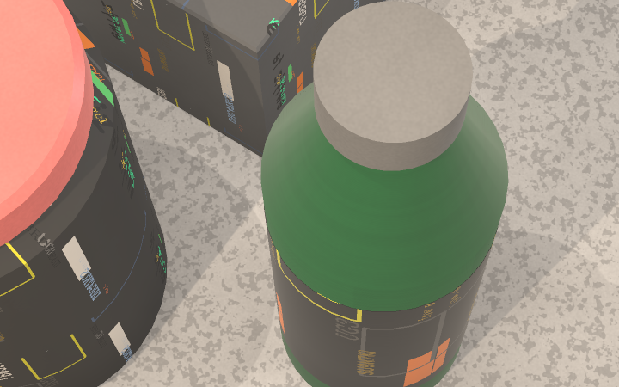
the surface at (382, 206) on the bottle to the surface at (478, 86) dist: 166 millimeters
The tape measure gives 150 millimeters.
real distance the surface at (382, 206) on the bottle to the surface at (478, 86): 150 millimeters
